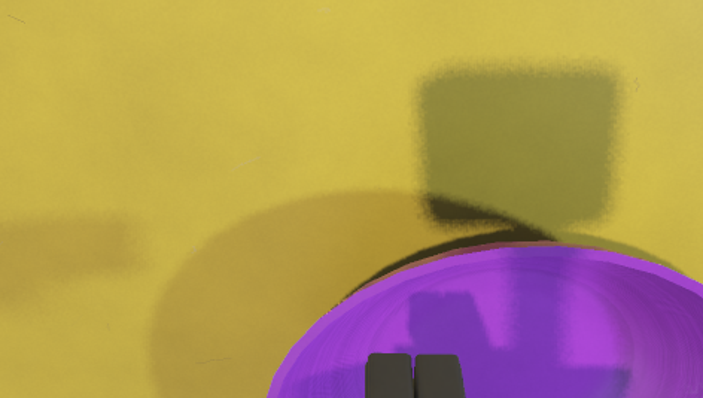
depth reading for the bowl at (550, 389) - 23.1 cm.
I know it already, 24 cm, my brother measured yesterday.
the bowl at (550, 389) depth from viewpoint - 24 cm.
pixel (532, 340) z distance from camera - 22.7 cm.
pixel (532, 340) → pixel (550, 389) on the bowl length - 2.6 cm.
